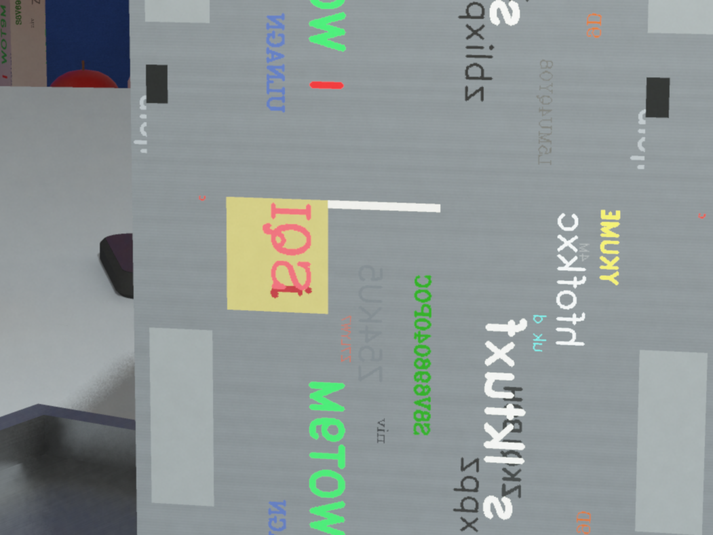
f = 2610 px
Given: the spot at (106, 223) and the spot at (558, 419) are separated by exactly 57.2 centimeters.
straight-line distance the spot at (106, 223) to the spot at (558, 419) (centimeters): 57.2
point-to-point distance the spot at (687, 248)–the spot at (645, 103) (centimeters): 2
